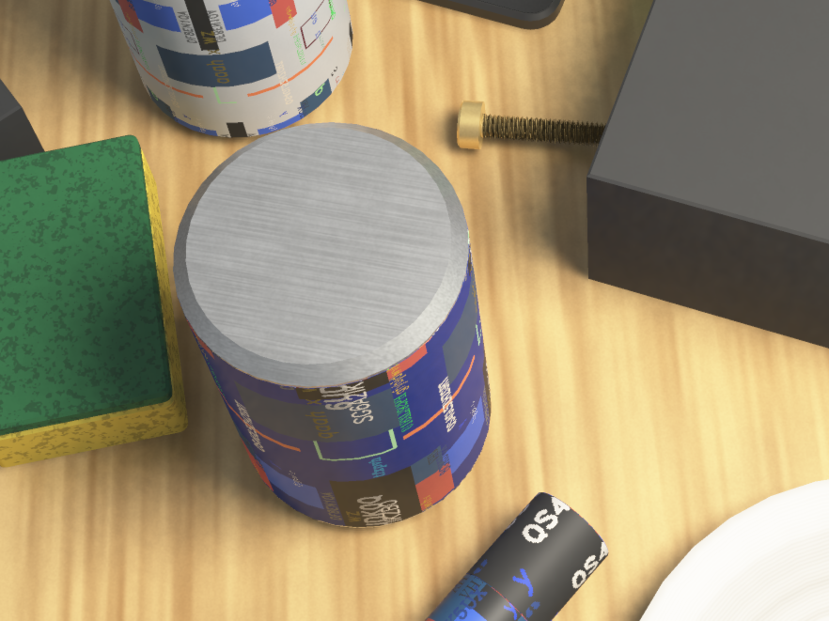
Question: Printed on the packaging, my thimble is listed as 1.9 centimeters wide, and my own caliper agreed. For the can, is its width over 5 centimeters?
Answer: yes

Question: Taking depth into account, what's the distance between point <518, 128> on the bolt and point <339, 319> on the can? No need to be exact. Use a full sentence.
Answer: As the crow flies, point <518, 128> on the bolt to point <339, 319> on the can is 16 centimeters.

